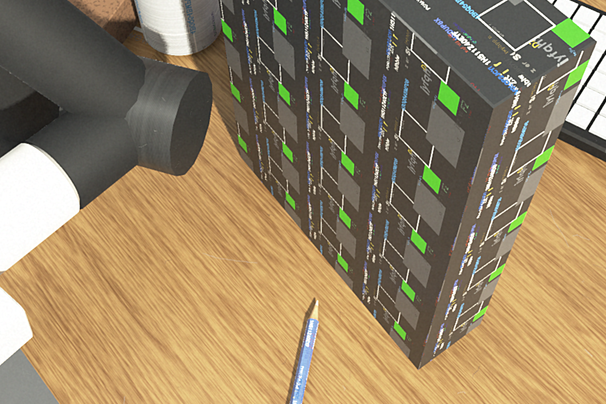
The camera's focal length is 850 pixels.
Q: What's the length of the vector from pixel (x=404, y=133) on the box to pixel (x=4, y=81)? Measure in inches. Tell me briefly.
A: That's roughly 11.7 in.
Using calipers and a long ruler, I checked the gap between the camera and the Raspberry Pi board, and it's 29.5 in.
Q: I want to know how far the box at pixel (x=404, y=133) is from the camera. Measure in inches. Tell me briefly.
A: It's 15.2 in away.
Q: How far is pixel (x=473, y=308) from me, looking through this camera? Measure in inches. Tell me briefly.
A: 20.7 in or so.
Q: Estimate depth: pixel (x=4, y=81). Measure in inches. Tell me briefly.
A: Looks like 21.9 in.
